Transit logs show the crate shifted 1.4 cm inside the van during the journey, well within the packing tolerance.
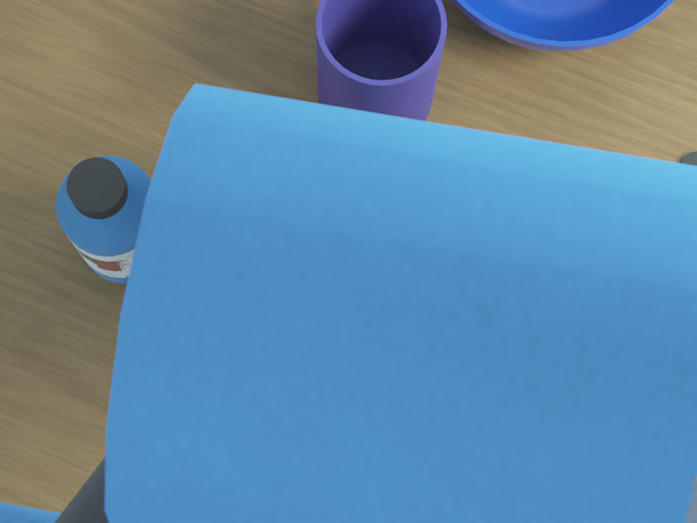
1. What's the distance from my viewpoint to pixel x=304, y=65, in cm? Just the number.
84.3
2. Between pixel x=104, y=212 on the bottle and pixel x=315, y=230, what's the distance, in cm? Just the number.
47.6
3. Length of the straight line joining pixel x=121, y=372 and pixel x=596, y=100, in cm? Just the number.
63.7
